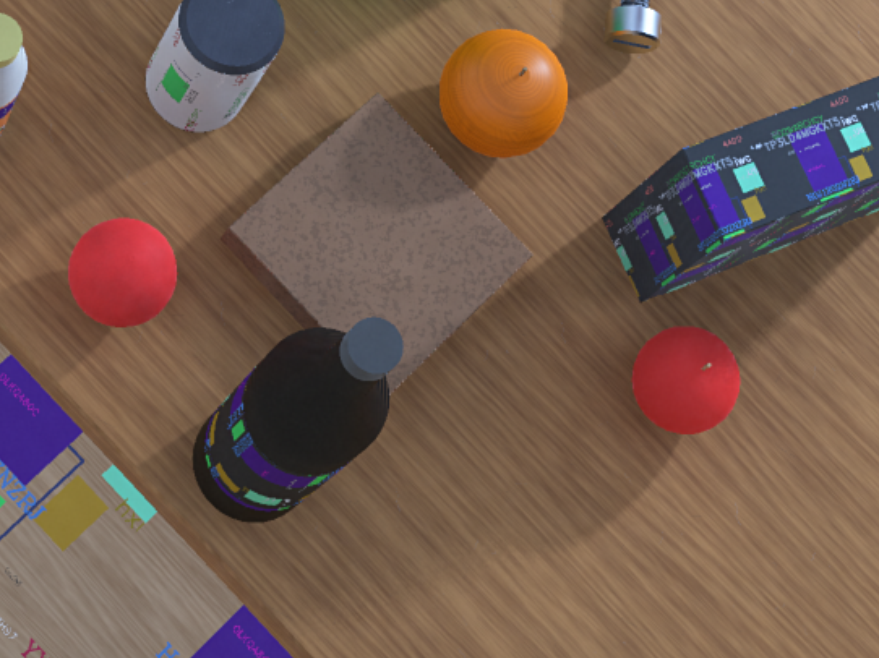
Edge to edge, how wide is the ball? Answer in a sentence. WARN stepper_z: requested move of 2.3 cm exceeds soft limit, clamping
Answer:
The ball measures 6 cm across.
